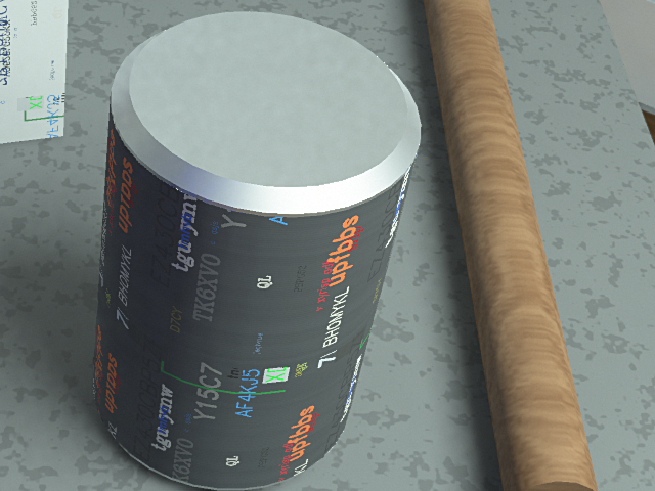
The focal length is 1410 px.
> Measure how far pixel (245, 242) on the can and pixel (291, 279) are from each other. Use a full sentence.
The segment joining pixel (245, 242) on the can and pixel (291, 279) has a length of 16 mm.
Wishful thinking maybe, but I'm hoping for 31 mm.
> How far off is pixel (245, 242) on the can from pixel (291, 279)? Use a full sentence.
The vector from pixel (245, 242) on the can to pixel (291, 279) has a length of 16 mm.
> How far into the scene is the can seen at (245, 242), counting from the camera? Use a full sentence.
The range from the camera to the can seen at (245, 242) is 314 mm.
